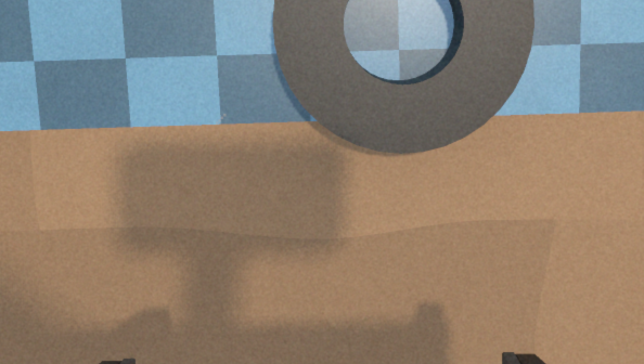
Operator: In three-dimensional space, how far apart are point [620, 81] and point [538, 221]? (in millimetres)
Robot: 48 millimeters
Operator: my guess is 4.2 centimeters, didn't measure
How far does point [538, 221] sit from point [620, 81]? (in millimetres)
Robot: 48 millimeters
